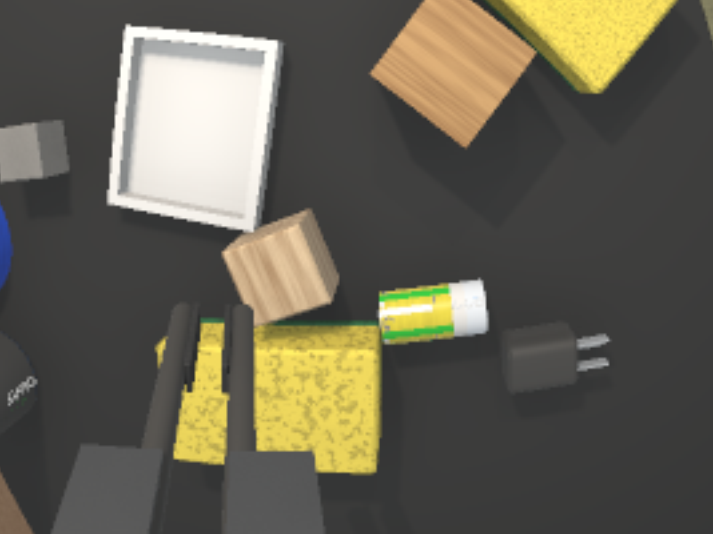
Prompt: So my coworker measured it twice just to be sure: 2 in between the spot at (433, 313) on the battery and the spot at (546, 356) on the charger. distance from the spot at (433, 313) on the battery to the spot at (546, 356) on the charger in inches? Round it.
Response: 2 in, going by the figure you gave.

